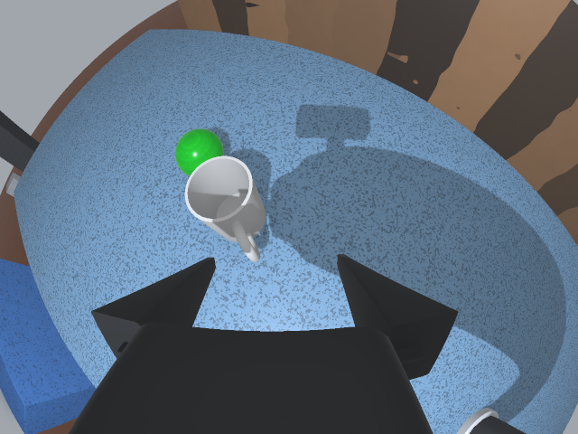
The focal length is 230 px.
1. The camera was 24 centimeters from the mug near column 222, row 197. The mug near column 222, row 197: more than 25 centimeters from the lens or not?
no
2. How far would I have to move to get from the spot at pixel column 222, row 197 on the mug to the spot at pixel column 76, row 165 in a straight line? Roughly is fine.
I get 35 centimeters.
